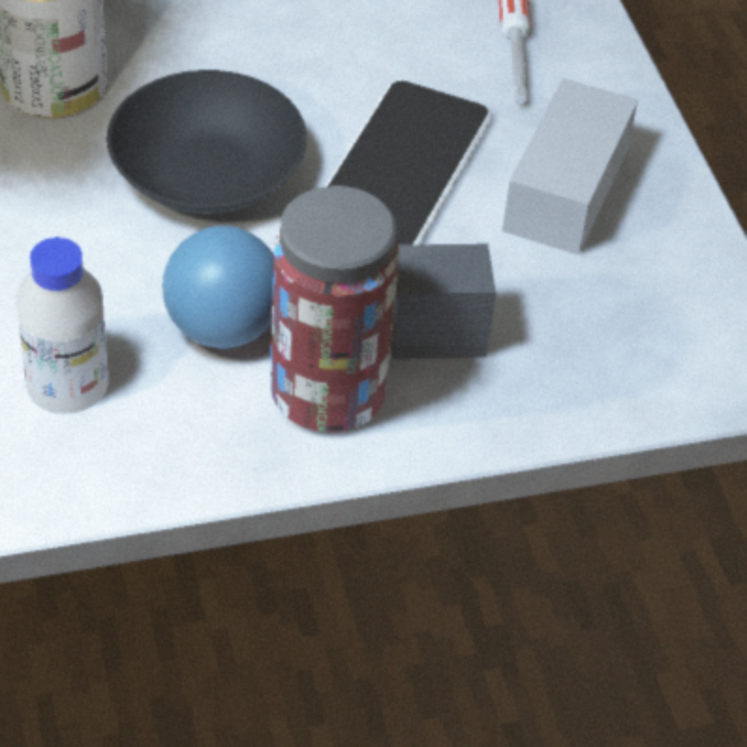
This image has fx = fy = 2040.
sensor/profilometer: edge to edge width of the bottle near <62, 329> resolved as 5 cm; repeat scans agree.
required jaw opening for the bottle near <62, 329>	5 cm
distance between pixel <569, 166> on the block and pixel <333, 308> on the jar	25.3 cm
